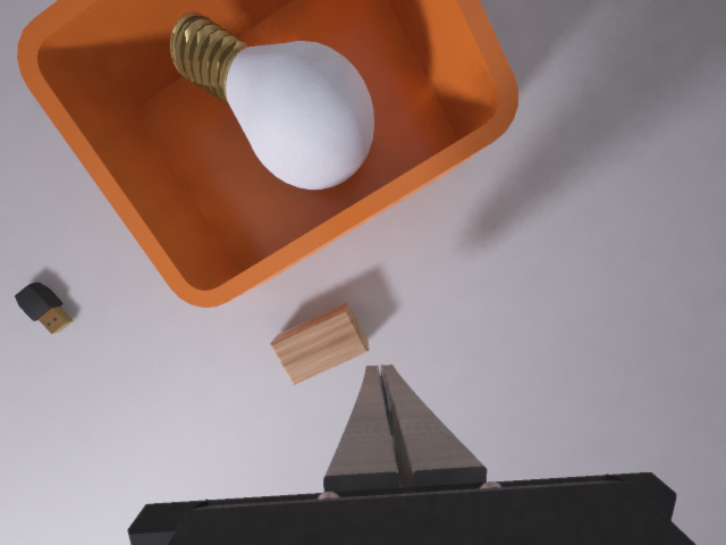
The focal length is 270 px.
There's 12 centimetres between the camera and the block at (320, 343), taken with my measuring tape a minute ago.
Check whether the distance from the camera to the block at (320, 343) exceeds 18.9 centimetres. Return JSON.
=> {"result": false}
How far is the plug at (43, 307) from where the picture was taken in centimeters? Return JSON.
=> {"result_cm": 12.5}
